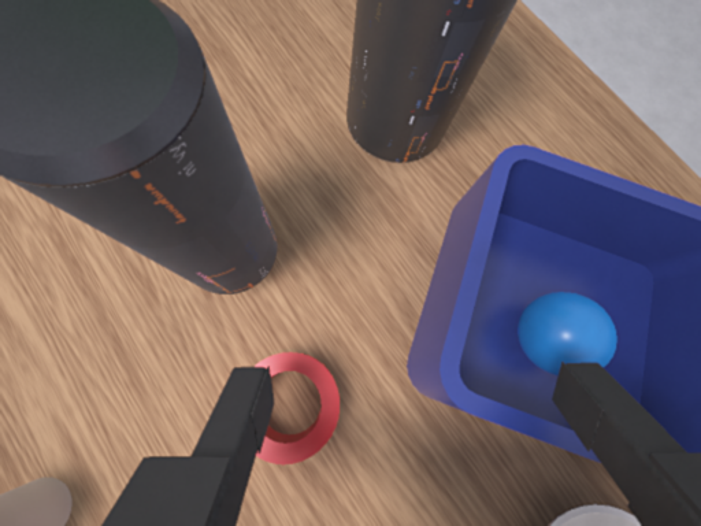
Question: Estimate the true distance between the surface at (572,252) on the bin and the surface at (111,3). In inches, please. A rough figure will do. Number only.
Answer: 9

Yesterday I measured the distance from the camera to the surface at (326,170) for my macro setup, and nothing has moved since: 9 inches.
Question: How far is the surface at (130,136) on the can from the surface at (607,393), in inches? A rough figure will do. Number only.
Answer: 6

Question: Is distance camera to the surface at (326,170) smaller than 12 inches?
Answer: yes

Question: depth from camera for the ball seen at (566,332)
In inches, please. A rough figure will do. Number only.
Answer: 7

